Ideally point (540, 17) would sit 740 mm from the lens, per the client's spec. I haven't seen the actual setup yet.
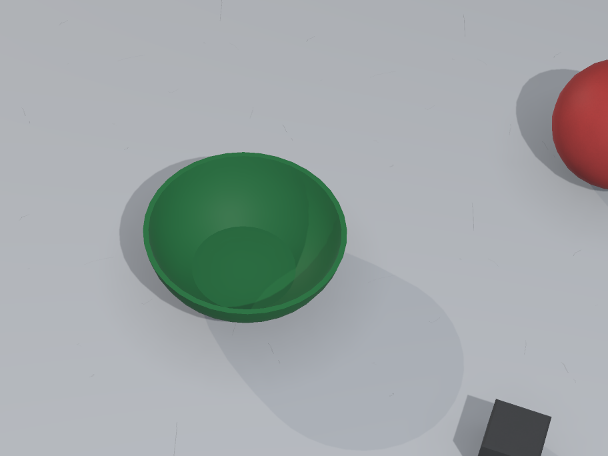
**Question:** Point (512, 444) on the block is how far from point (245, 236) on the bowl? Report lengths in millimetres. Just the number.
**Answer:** 201

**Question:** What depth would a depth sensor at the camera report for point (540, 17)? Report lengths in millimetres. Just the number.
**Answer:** 926

